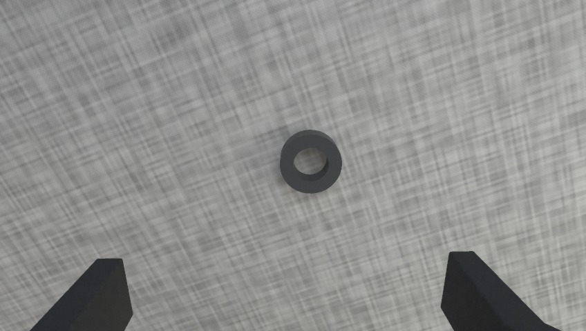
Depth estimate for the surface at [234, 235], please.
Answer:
37.7 centimeters.
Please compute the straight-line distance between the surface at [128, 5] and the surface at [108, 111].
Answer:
9.4 centimeters.
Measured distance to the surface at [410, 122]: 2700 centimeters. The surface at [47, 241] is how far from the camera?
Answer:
37.6 centimeters.
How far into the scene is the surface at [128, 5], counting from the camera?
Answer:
30.7 centimeters.
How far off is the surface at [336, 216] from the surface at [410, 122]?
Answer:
11.6 centimeters.
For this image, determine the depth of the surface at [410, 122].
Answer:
2700 centimeters can't be right. It looks like about 34.2 centimeters.
